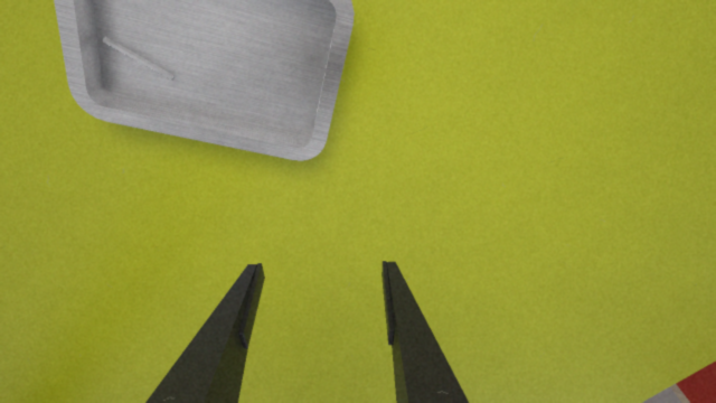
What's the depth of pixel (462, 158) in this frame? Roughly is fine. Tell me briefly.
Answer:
The z-distance from the camera to pixel (462, 158) is 22 cm.
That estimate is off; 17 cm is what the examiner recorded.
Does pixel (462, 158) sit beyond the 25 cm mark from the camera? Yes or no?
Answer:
No
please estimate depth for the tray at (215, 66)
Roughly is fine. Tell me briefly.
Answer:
The depth of the tray at (215, 66) is 14 cm.
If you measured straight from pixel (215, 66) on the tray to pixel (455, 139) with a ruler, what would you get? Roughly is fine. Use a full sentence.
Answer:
The distance from pixel (215, 66) on the tray to pixel (455, 139) is 10 cm.
